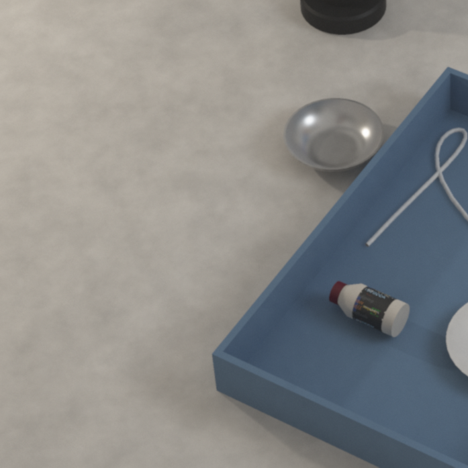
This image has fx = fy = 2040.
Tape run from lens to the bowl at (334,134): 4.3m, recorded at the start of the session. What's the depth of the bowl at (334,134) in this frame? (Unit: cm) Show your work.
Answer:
Distance = 430.0 cm (from the question)
So the depth is 430.0 cm.
